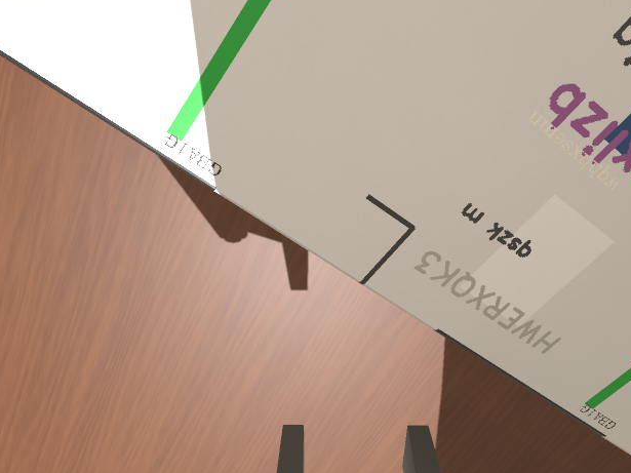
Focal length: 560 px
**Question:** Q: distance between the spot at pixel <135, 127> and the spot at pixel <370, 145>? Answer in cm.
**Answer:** 4.1cm

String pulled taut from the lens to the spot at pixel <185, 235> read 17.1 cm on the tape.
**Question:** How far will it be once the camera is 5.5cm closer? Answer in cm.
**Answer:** 11.6cm

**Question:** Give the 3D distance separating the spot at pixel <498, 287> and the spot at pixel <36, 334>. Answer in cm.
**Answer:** 15.3cm

